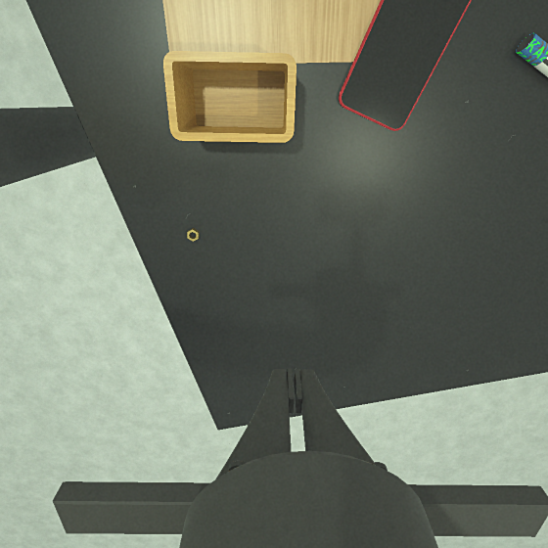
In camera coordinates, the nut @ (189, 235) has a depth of 418 millimeters.
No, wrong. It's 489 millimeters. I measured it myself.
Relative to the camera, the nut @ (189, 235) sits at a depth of 489 millimeters.
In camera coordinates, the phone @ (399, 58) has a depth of 394 millimeters.
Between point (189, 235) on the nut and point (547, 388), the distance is 2004 millimeters.
